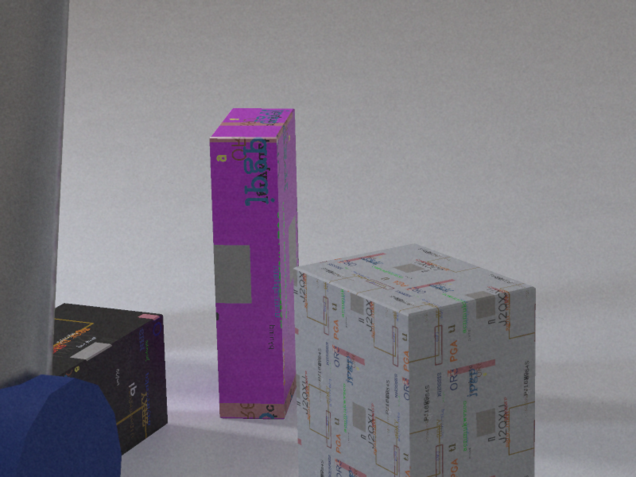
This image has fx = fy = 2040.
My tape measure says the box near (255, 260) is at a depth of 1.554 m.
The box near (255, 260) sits 1.554 m from the camera.
